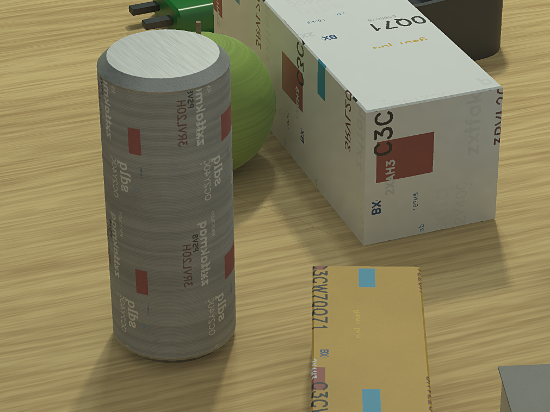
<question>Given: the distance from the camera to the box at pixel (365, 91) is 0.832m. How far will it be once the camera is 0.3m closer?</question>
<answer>0.532m</answer>
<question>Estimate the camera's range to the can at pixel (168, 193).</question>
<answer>0.725m</answer>
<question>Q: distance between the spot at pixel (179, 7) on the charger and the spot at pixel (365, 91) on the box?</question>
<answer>0.239m</answer>
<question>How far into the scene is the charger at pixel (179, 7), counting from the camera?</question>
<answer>1.042m</answer>
